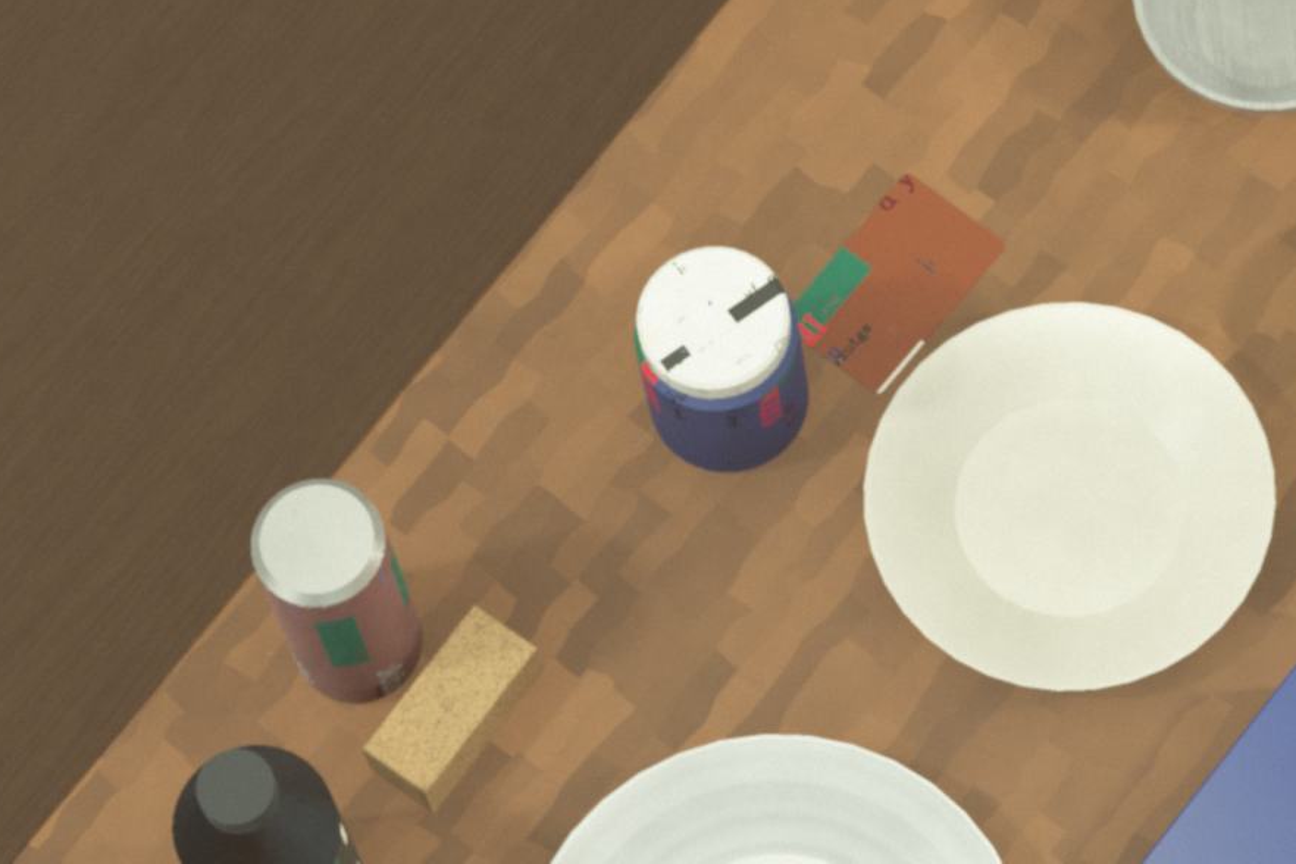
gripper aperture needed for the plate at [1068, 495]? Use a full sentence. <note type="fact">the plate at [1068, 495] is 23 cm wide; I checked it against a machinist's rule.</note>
The plate at [1068, 495] has a width of 23 cm.
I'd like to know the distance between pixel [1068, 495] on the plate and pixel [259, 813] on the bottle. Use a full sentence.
Between pixel [1068, 495] on the plate and pixel [259, 813] on the bottle, the distance is 53 cm.
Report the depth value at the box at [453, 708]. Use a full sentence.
In camera coordinates, the box at [453, 708] has a depth of 342 cm.
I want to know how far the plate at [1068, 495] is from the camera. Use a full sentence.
The camera is separated from the plate at [1068, 495] by 348 cm.
